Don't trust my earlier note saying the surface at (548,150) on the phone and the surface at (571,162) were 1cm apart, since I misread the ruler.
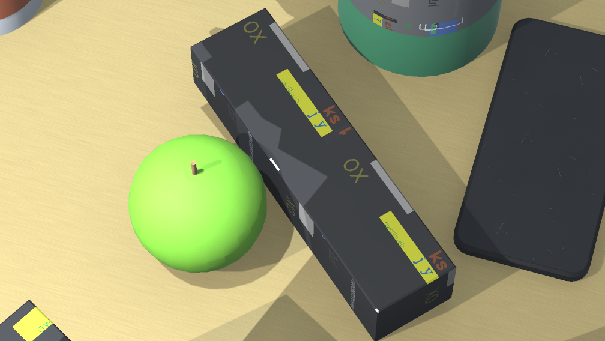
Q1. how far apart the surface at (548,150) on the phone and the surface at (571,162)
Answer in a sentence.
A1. The vector from the surface at (548,150) on the phone to the surface at (571,162) has a length of 1.3cm.

